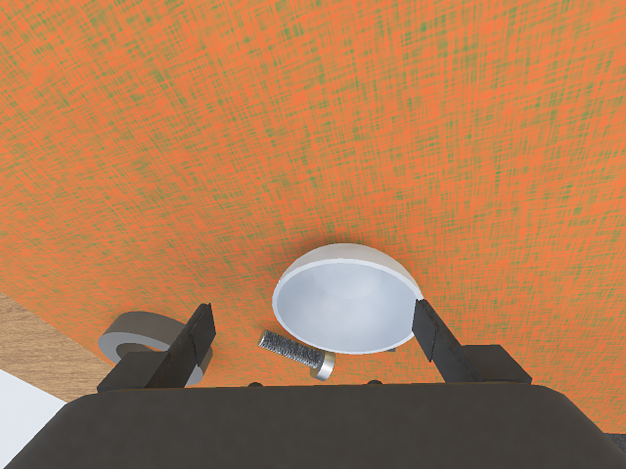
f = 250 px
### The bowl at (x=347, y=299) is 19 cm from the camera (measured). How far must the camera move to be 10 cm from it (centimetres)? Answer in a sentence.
That would be 9 cm.

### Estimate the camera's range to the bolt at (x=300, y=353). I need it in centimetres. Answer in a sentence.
The distance between the lens and the bolt at (x=300, y=353) is 22.1 cm.

